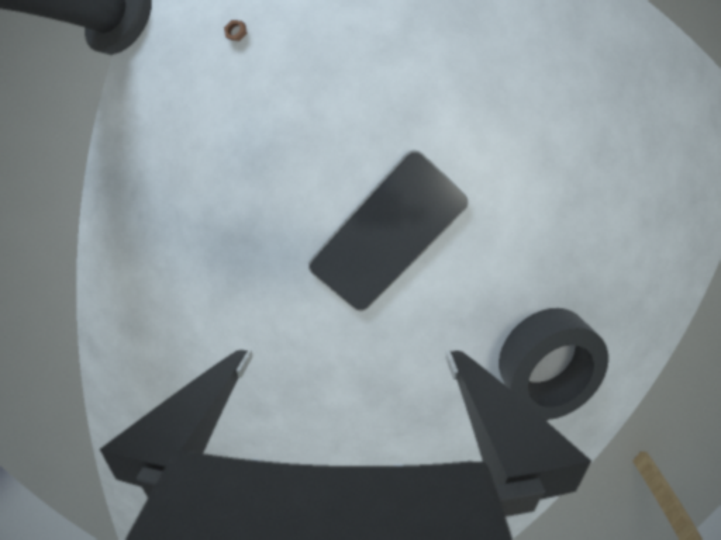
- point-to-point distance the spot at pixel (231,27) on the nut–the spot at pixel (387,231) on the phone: 0.248 m
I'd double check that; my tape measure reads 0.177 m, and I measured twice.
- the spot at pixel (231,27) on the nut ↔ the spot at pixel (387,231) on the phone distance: 0.177 m
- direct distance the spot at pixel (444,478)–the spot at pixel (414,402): 0.245 m
